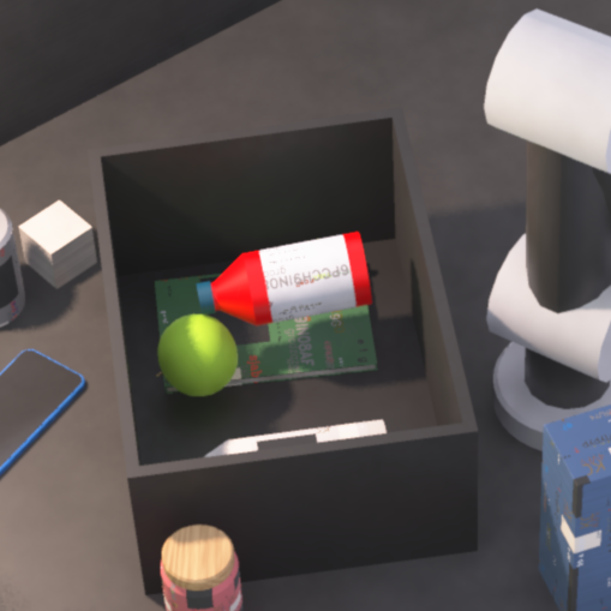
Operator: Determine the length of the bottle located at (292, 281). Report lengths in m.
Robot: 0.16 m
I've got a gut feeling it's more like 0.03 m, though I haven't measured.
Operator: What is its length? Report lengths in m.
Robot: 0.16 m
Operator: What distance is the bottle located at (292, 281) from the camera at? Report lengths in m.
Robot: 2.47 m
